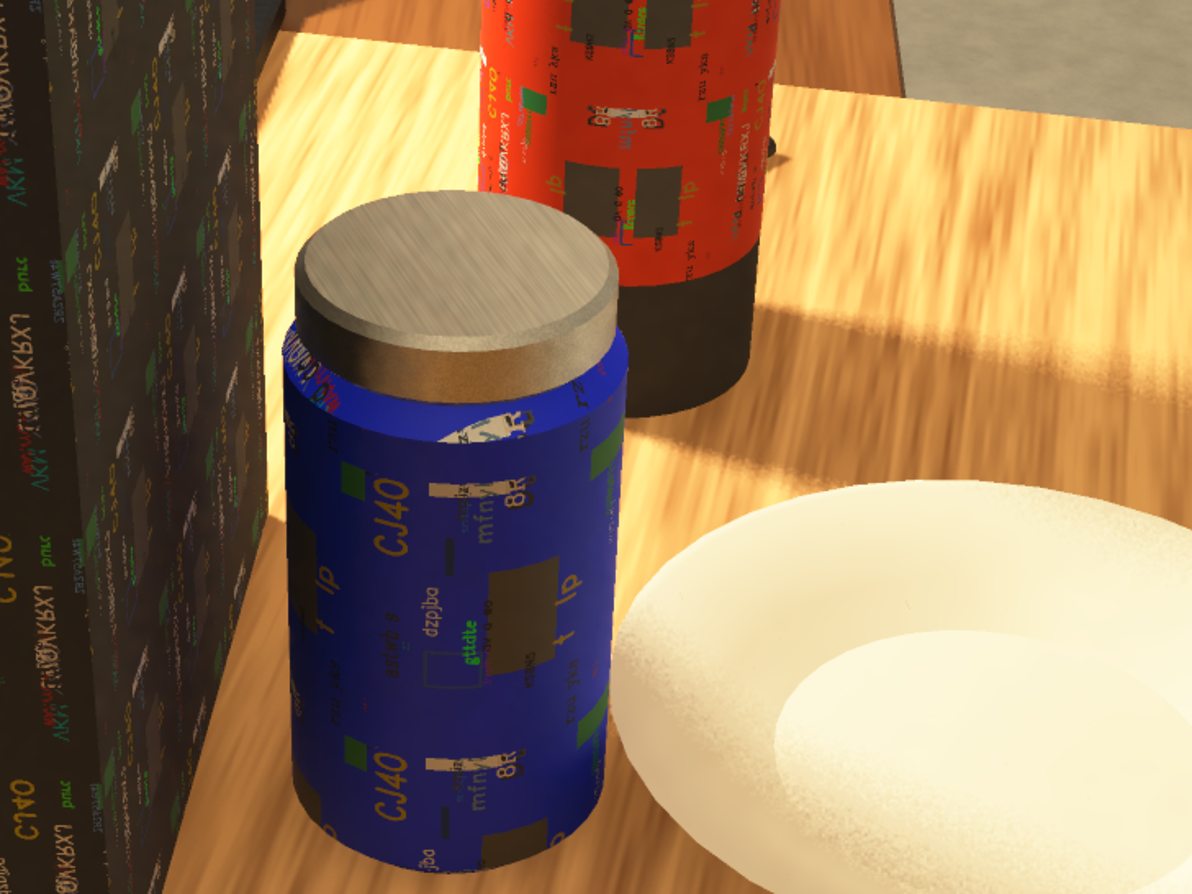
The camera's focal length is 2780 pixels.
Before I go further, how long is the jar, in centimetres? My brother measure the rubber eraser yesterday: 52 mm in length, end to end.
14 cm

